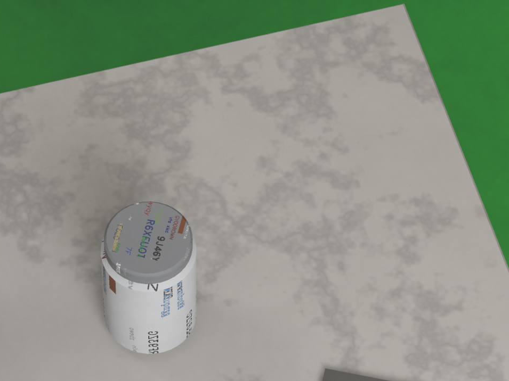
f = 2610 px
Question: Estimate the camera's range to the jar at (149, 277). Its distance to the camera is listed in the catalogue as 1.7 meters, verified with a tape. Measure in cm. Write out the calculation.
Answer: Distance = 170.0 cm (your figure)
No estimate is needed, so the answer is 170.0 cm.
